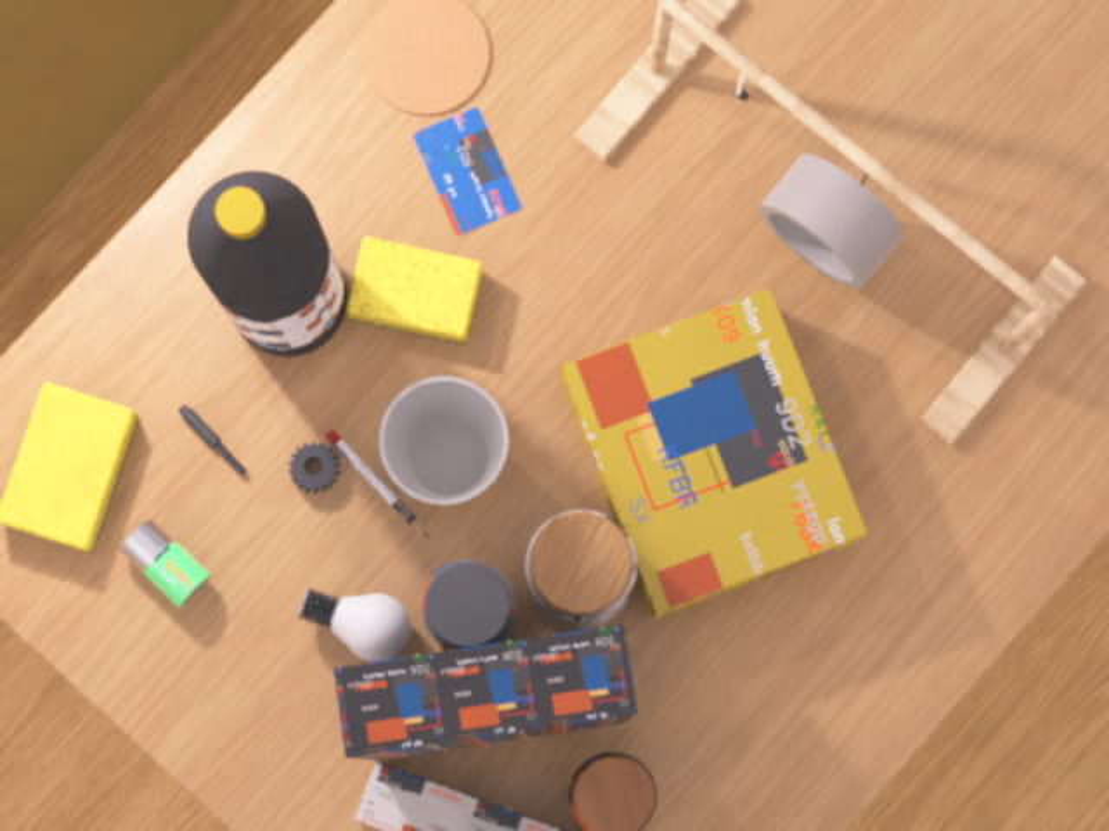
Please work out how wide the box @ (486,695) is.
0.06 m
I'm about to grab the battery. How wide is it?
0.03 m
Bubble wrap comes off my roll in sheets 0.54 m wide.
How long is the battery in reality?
0.06 m
